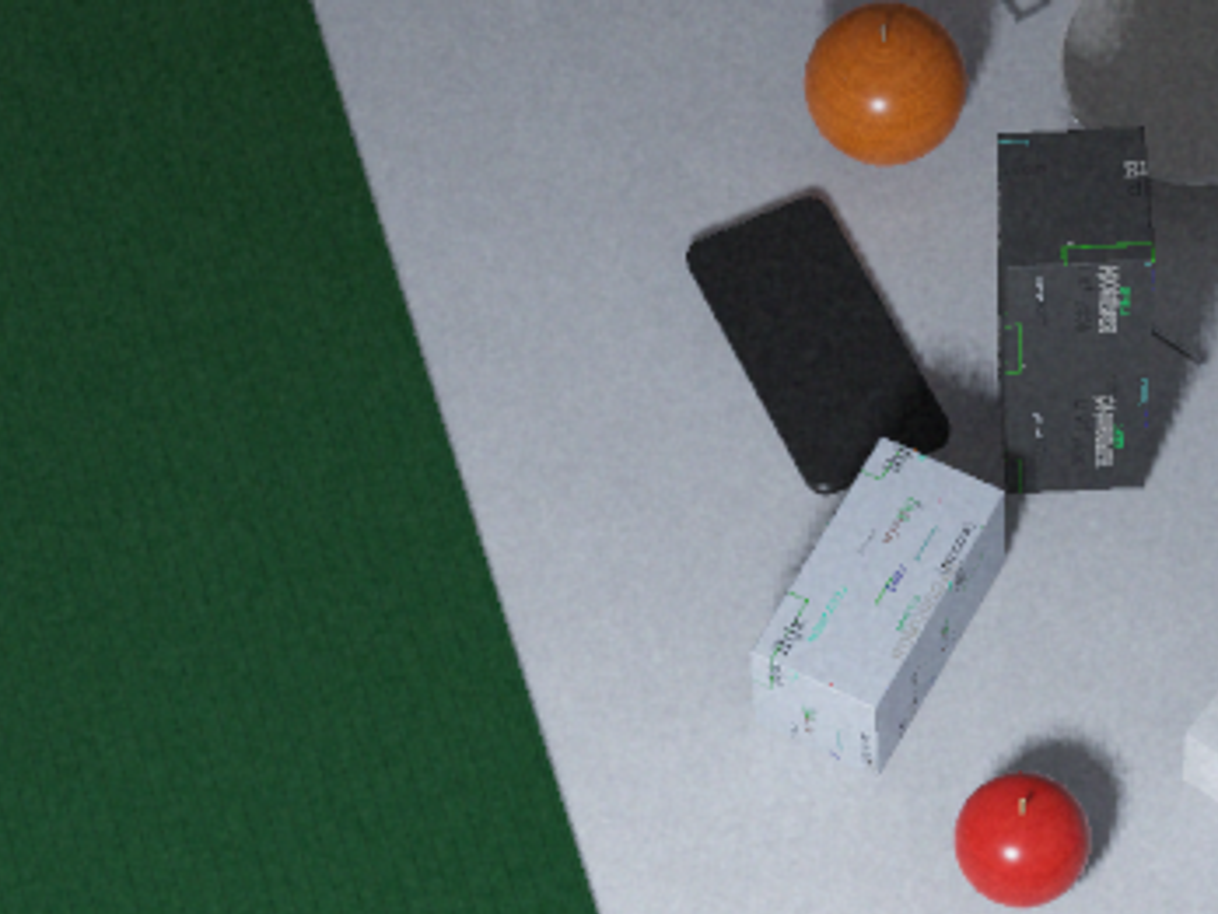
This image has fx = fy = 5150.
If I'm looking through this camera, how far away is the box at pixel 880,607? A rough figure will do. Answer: around 2.3 m
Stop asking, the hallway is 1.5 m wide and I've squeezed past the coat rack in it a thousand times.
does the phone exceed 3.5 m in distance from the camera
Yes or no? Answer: no
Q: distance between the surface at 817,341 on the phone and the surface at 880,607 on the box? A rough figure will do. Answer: around 0.2 m
